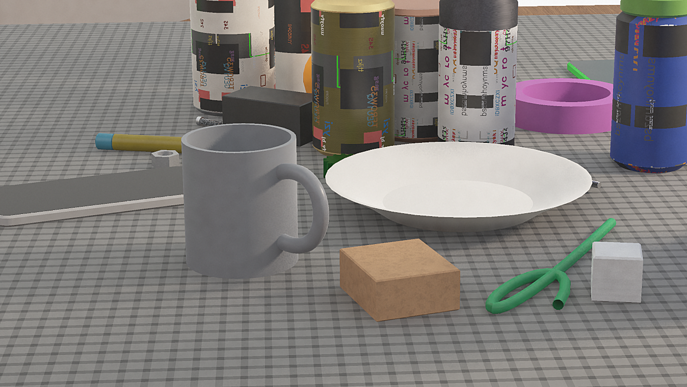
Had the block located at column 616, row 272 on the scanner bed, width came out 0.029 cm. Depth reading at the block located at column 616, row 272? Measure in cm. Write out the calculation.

0.029 cm can't be right, so I'll go by the picture.
True size ≈ 2.9 cm
Opposite edges: (591, 271), (642, 273)
Apparent size = sqrt((642 - 591)^2 + (273 - 271)^2) = 51 px
Focal length ≈ 1500 px
Depth = focal length * true size / apparent size = 1500 * 2.9 / 51 = 85.3 cm
